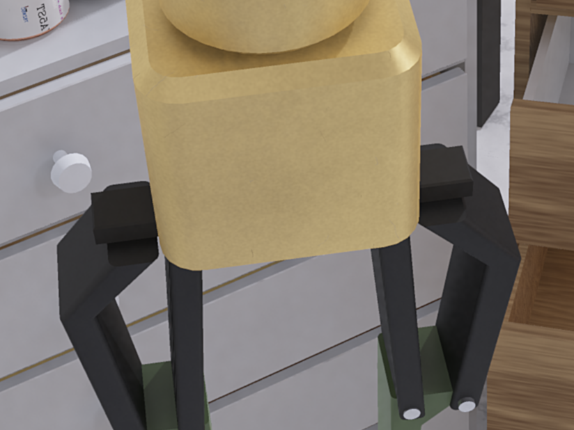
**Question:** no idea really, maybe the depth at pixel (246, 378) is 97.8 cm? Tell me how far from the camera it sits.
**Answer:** 128 cm

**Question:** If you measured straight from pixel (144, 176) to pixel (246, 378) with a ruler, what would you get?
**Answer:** 25 cm

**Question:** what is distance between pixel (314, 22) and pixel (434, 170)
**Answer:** 7.5 cm

